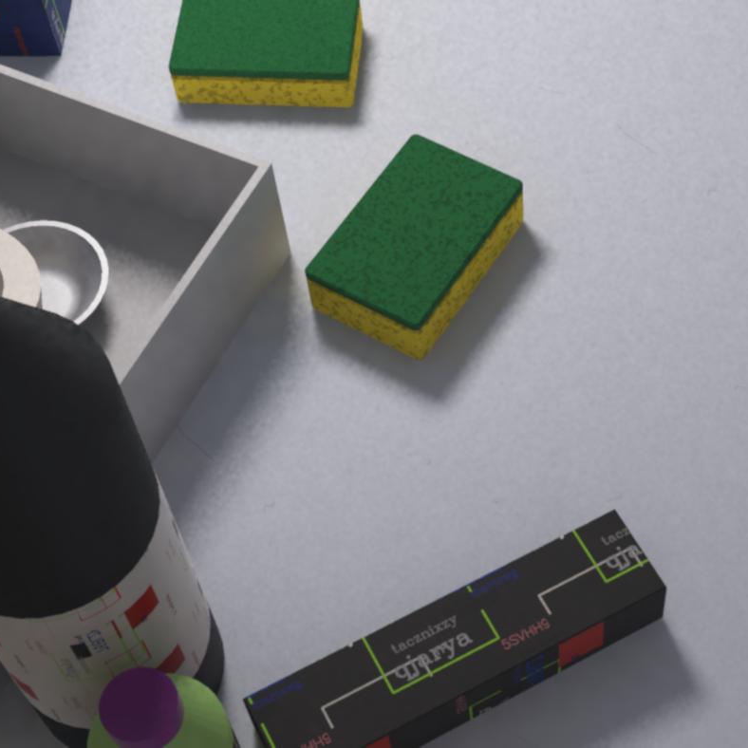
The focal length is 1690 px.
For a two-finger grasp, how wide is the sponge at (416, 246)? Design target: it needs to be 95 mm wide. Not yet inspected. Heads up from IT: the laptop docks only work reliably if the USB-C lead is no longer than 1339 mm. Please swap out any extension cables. About 76 mm.
